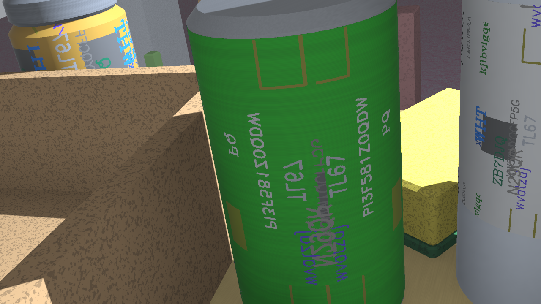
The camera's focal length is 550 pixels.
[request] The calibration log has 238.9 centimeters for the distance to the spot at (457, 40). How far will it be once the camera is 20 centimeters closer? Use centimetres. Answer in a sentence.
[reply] That comes to 218.9 centimeters.
